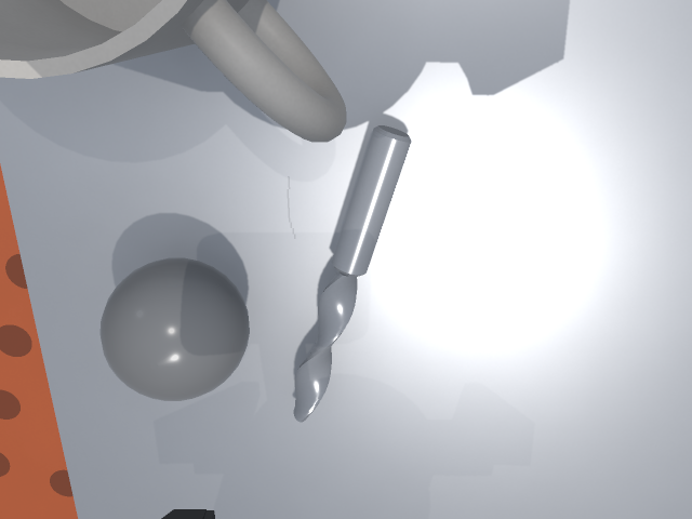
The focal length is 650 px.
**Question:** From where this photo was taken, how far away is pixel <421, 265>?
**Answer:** 8 inches

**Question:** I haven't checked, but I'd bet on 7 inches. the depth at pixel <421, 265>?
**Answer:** 8 inches

